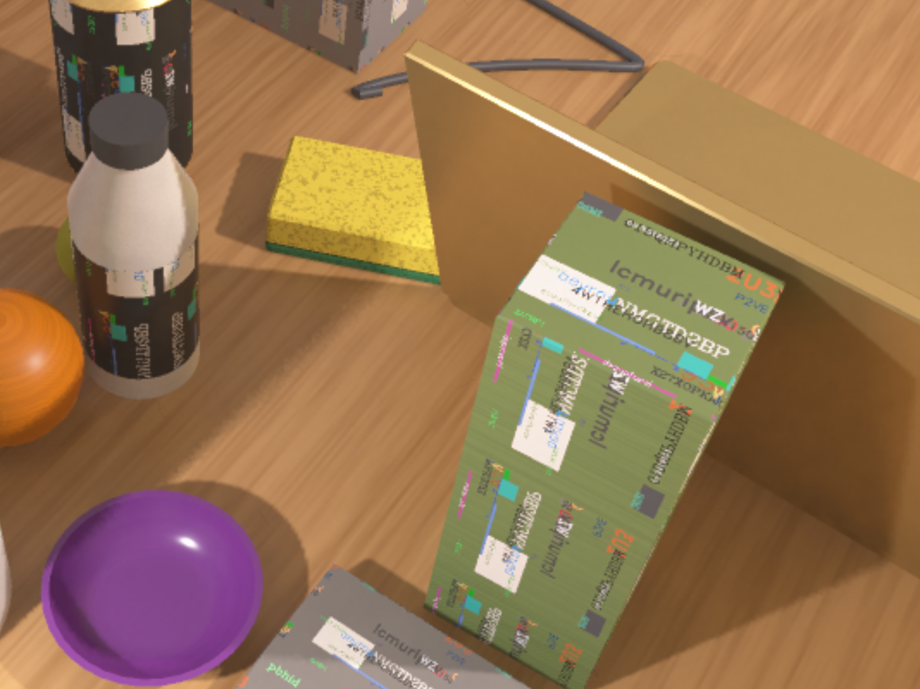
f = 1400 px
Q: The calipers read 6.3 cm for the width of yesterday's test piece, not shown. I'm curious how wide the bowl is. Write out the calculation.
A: Distance ≈ 55.1 cm
Edge pixels: (42, 589), (262, 589)
Apparent size = 262 - 42 = 220 px
Real size = distance * apparent size / focal length = 55.1 * 220 / 1400 = 8.7 cm
